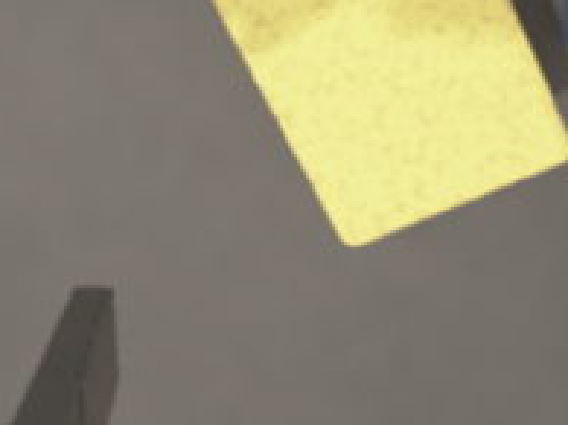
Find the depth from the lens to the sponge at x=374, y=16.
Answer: About 10.2 in
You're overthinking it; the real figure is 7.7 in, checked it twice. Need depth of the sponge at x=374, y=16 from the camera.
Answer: 7.7 in
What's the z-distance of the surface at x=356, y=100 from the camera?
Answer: About 8 in
